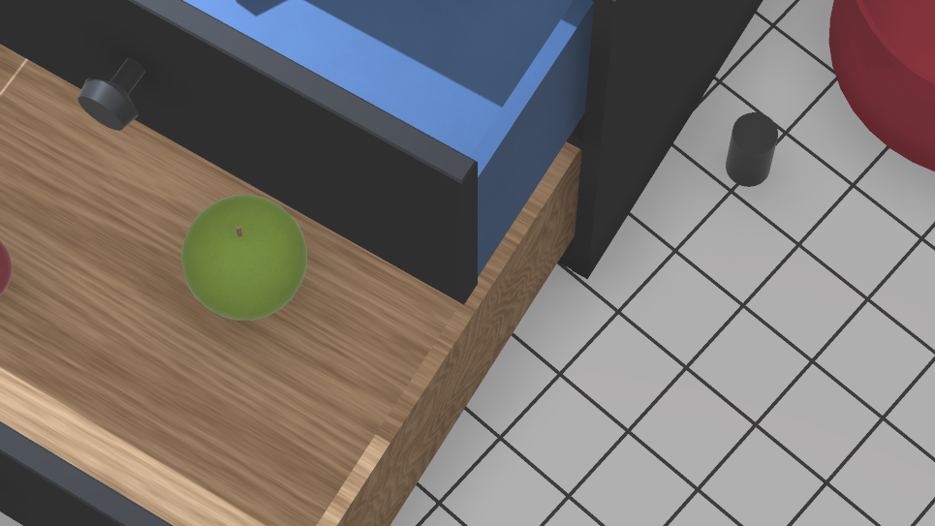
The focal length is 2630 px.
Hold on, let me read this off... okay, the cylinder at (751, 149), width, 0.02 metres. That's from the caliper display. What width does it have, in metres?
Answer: 0.02 metres
